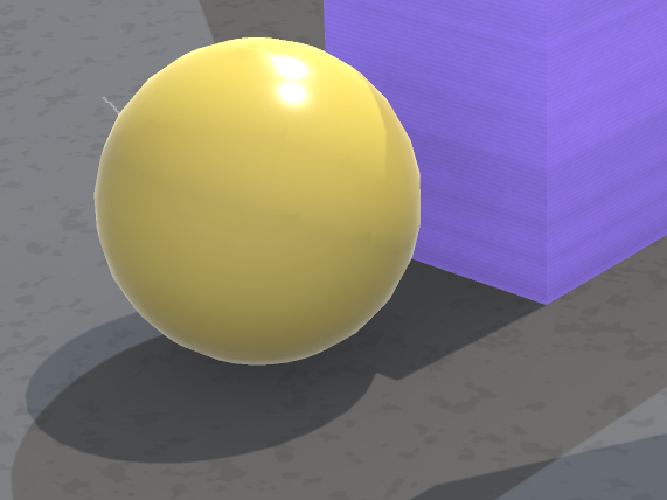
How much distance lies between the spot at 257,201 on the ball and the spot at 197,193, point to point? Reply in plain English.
Going straight from the spot at 257,201 on the ball to the spot at 197,193 covers 7 mm.
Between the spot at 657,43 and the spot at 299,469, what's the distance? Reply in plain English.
As the crow flies, the spot at 657,43 to the spot at 299,469 is 80 mm.
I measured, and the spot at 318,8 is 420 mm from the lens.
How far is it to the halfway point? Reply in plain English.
Going by the figure you gave, it's 210 mm.
